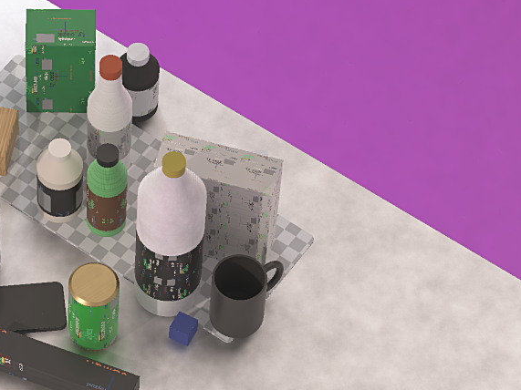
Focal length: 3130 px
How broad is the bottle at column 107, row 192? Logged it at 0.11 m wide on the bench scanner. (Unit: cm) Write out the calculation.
Real span = 11.0 cm (given)
Answer: 11.0 cm
